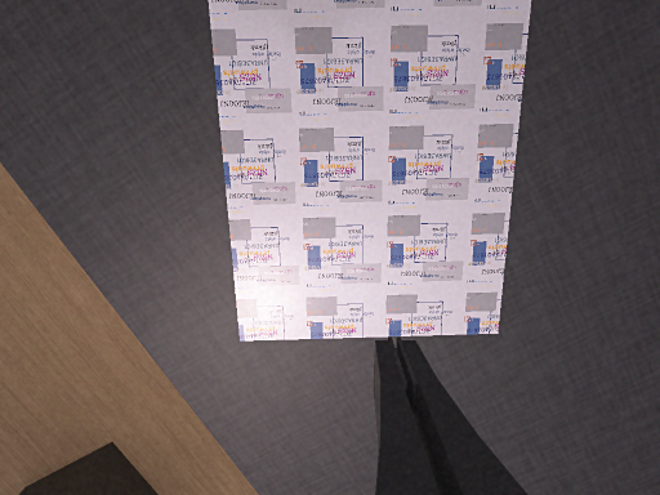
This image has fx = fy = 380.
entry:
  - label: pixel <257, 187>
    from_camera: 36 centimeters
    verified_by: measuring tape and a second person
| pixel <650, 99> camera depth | 34.6 centimeters |
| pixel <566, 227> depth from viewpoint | 37.5 centimeters |
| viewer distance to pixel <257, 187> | 36 centimeters |
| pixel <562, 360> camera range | 41.4 centimeters |
